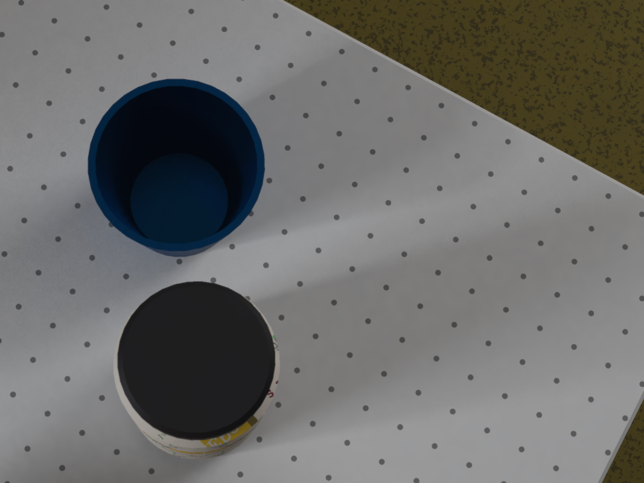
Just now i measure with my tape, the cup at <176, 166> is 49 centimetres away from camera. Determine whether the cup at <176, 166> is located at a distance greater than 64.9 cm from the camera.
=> no
